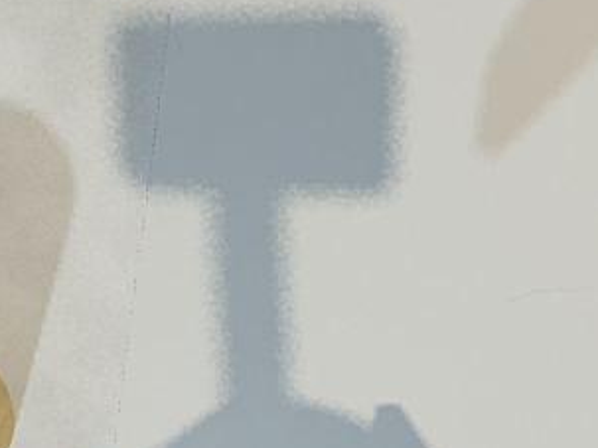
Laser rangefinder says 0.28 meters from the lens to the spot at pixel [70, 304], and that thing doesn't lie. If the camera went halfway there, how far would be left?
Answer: 0.14 meters
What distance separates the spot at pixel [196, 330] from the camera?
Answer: 0.269 meters
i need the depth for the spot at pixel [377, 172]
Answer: 0.243 meters
